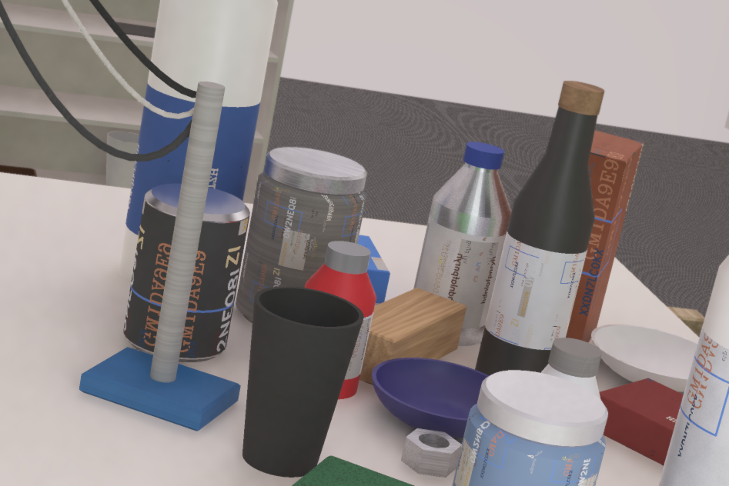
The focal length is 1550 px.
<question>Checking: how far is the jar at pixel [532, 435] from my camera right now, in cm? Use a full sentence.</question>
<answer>The distance between the lens and the jar at pixel [532, 435] is 81.6 cm.</answer>
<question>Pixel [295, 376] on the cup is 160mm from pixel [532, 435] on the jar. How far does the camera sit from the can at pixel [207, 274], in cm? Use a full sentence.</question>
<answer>The can at pixel [207, 274] has a depth from the camera of 104 cm.</answer>
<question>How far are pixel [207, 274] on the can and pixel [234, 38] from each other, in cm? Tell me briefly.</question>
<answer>Straight-line distance, pixel [207, 274] on the can to pixel [234, 38]: 19 cm.</answer>
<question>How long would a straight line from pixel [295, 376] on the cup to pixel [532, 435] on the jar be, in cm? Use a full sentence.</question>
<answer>Measured point to point, pixel [295, 376] on the cup and pixel [532, 435] on the jar are 16 cm apart.</answer>
